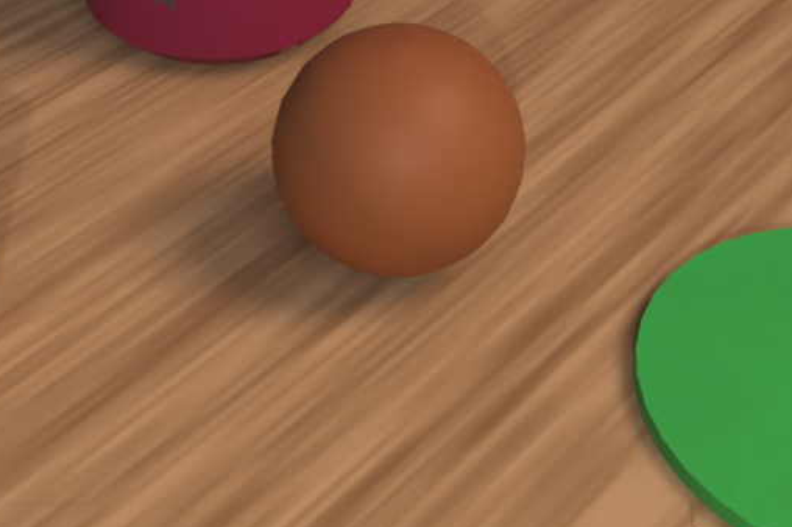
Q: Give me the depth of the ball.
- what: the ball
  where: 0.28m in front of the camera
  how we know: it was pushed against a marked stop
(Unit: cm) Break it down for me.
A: Depth ≈ 28.0 cm (from the question)
There's nothing to calculate: the depth is 28.0 cm.
